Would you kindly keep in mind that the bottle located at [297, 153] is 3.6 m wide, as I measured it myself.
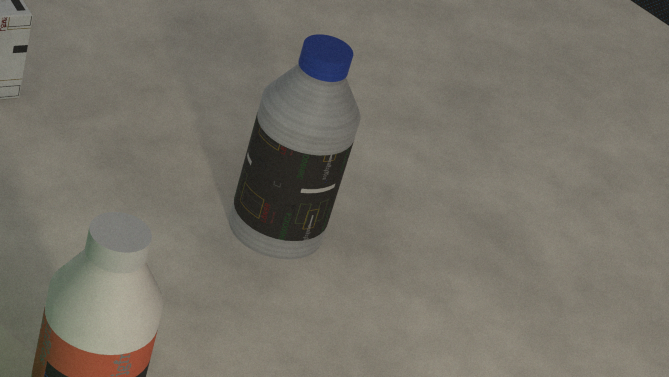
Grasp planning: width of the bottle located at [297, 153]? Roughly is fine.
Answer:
3.6 m can't be right. It looks like about 0.06 m.
